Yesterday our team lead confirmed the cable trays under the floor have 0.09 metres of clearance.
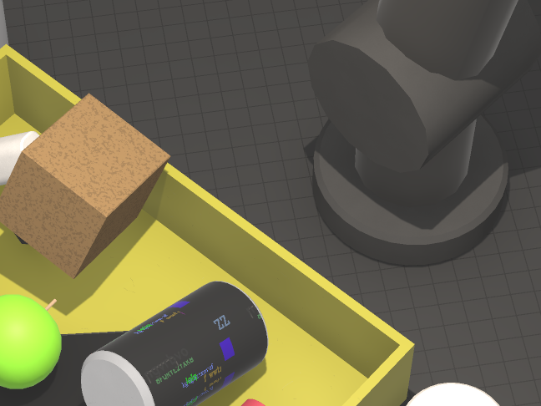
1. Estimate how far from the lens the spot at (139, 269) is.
1.46 metres
